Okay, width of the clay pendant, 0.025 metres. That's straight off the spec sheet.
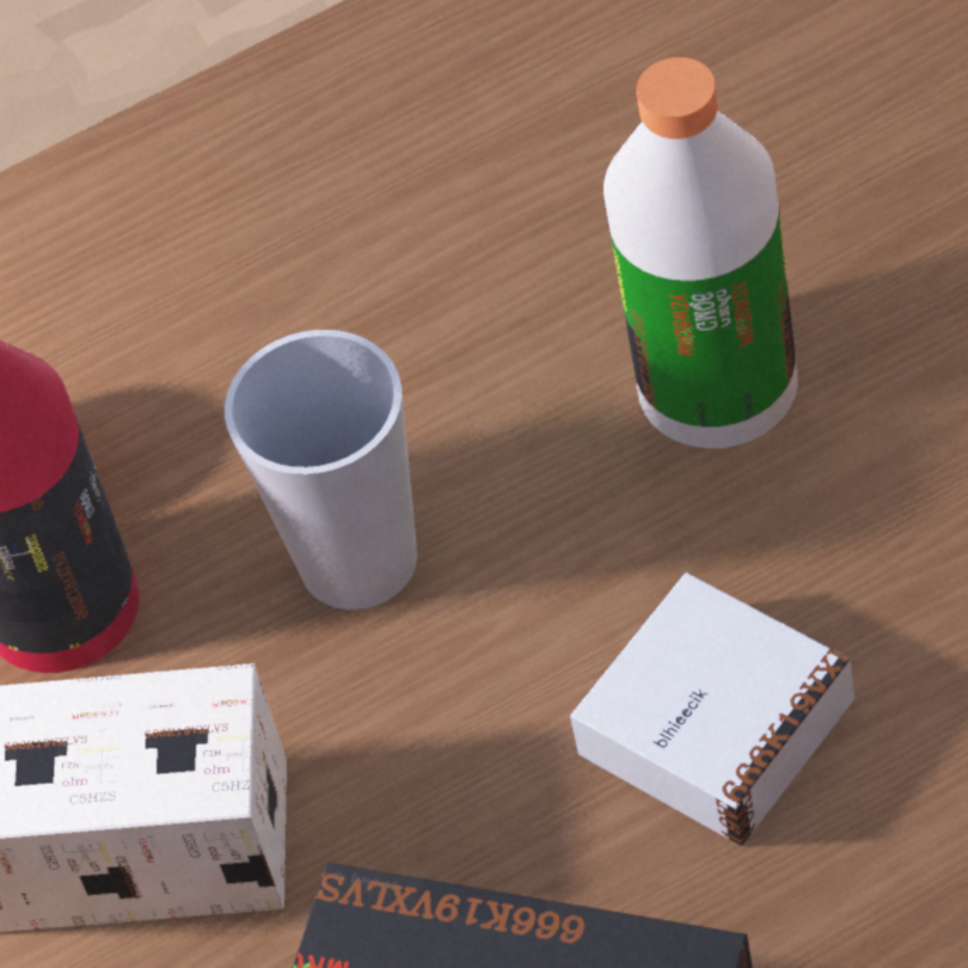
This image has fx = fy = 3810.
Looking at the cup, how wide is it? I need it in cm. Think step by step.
Distance from the camera ≈ 148.5 cm
Opposite edges: (265, 504), (405, 433)
Size in the image = √((405 − 265)² + (504 − 433)²) = 157 px
Physical size = distance from the camera × size in the image ÷ focal length = 148.5 × 157 ÷ 3810 = 6.1 cm
